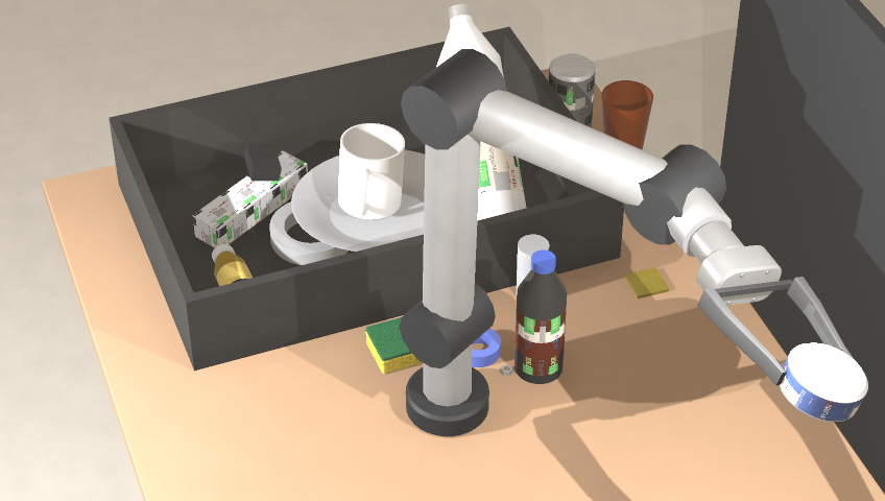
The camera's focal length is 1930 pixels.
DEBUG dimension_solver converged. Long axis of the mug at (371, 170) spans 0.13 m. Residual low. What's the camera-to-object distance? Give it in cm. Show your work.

Real span = 13.0 cm (as stated)
Edge pixels: (368, 218), (373, 124)
Span in the image = sqrt((373 - 368)^2 + (218 - 124)^2) = 94 px
Depth = focal length * real span / span in the image = 1930 * 13.0 / 94 = 266.9 cm
